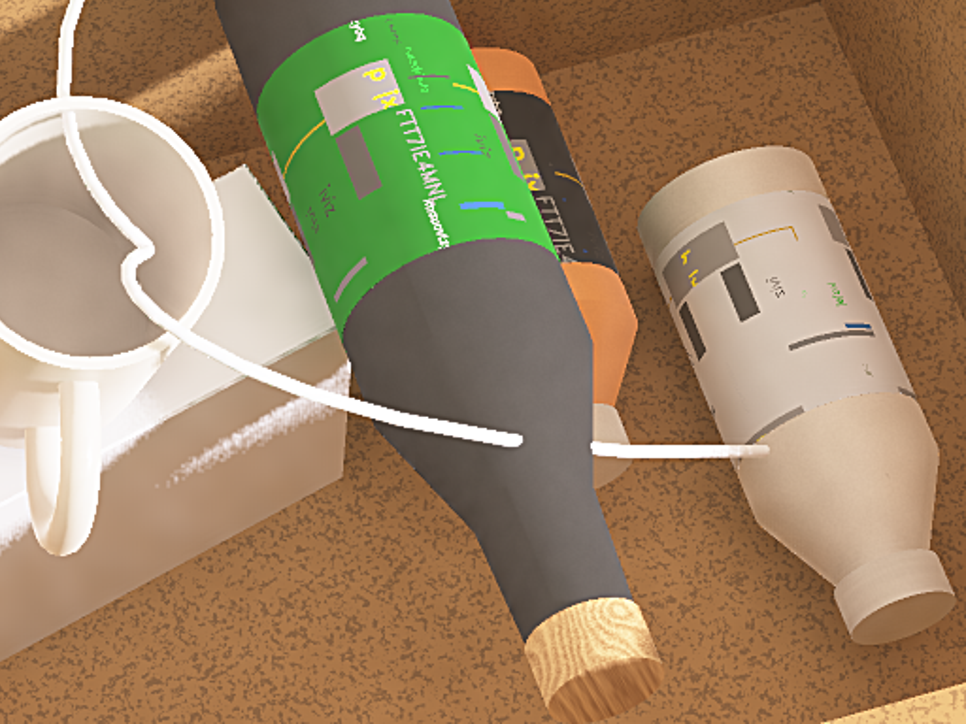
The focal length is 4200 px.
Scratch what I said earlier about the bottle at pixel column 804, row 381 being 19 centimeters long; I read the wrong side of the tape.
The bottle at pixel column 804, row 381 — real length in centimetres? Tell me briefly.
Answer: 14.2 cm, roughly.
